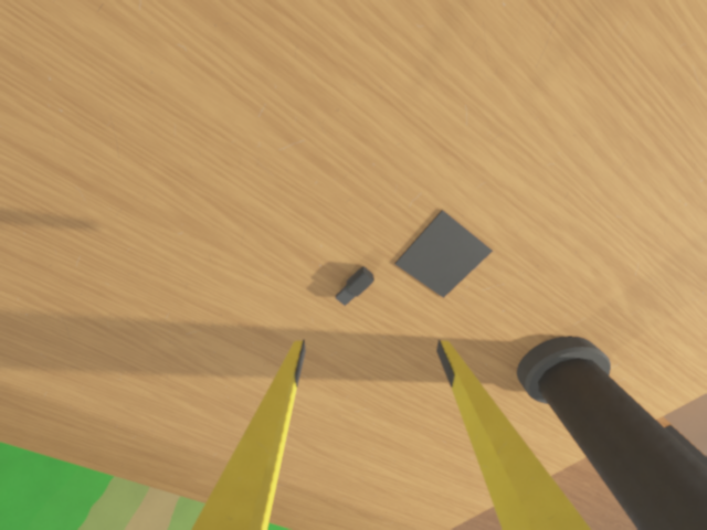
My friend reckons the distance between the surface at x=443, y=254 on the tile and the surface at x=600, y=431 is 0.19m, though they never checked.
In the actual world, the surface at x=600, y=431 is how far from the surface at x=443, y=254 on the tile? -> 0.197m
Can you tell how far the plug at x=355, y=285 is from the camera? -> 0.241m
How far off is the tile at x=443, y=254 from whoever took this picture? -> 0.242m
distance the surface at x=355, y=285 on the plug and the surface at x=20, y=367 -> 0.42m
